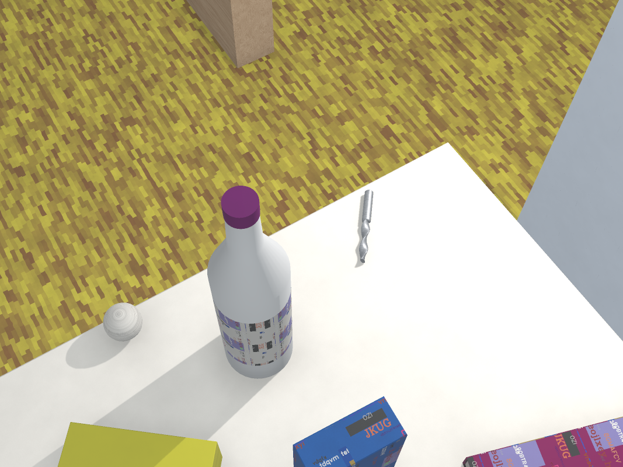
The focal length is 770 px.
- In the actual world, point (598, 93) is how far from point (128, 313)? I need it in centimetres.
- 71.9 cm.
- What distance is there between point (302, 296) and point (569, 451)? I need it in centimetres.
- 32.7 cm.
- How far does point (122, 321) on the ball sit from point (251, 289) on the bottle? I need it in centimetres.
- 22.6 cm.
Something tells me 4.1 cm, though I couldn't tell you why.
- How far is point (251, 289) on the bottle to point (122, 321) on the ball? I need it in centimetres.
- 22.6 cm.
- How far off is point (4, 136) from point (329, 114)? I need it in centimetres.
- 83.2 cm.
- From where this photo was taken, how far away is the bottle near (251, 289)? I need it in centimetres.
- 67.3 cm.
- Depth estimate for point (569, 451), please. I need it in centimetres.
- 78.8 cm.
